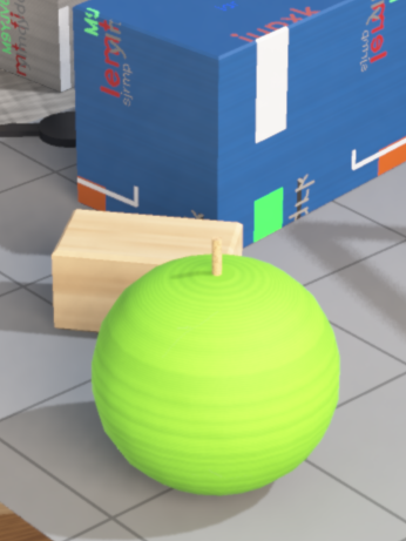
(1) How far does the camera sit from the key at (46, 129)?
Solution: 755 millimeters
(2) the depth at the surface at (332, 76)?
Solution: 690 millimeters
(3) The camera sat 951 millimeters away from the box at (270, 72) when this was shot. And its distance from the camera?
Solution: 951 millimeters
